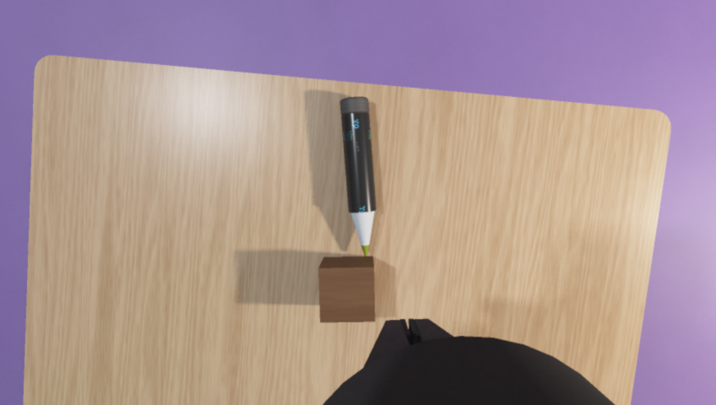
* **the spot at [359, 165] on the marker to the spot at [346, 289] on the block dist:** 73mm
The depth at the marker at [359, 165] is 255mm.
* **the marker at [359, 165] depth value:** 255mm
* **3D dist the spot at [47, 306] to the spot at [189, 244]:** 102mm
